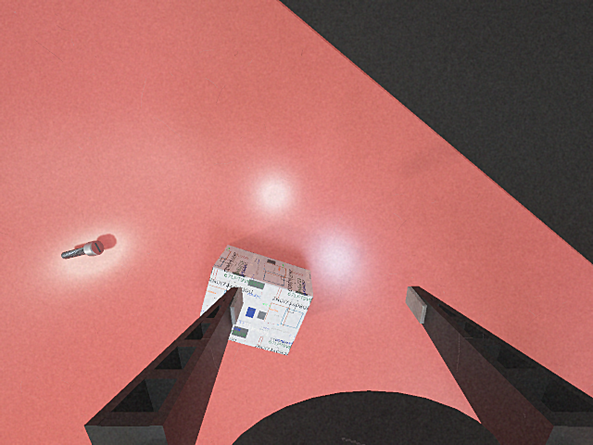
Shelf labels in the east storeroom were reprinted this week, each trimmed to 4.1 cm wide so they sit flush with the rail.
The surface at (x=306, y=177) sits 21.9 cm from the camera.
